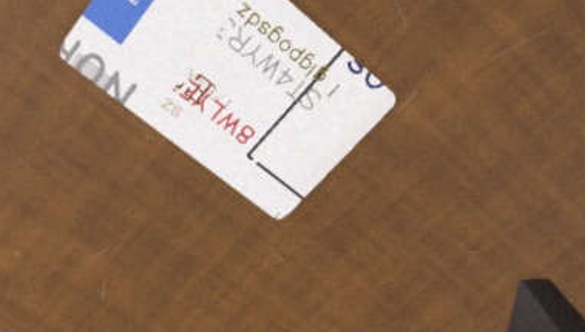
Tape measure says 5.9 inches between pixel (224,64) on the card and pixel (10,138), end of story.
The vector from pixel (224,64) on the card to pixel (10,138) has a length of 5.9 inches.
